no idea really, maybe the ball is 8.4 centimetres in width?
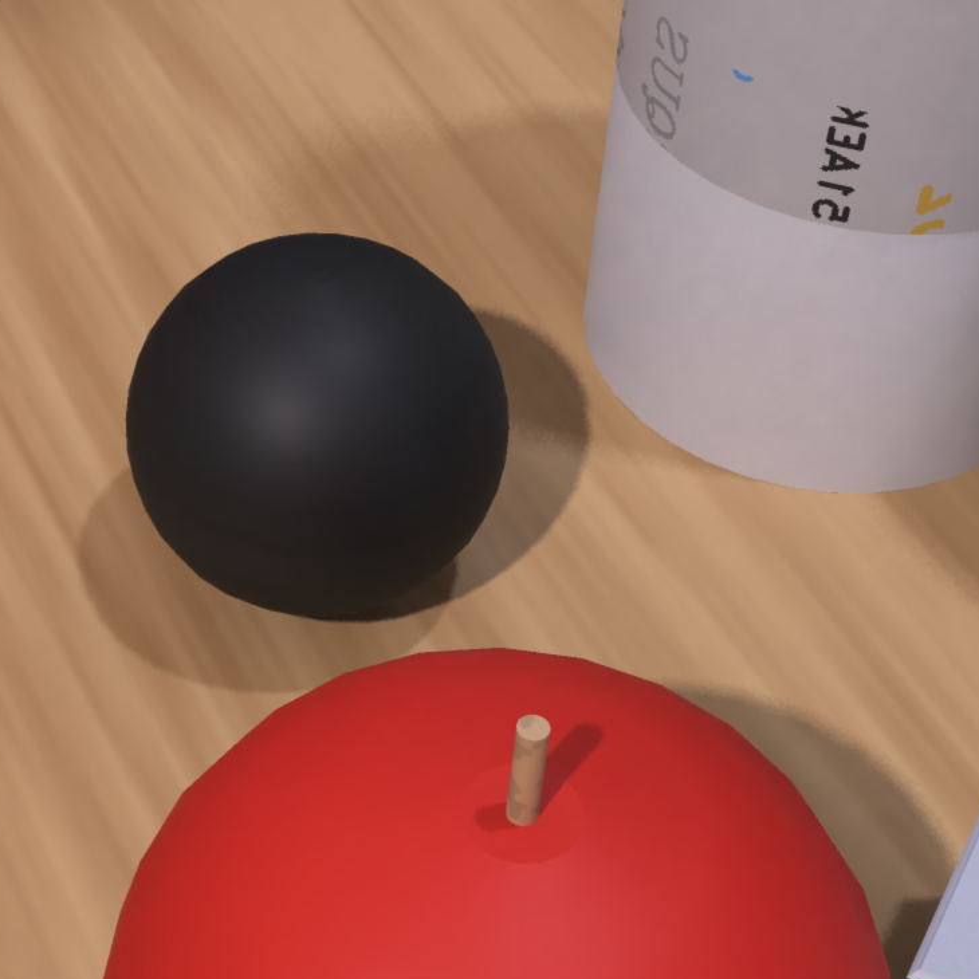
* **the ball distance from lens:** 26.2 centimetres
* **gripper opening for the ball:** 4.2 centimetres
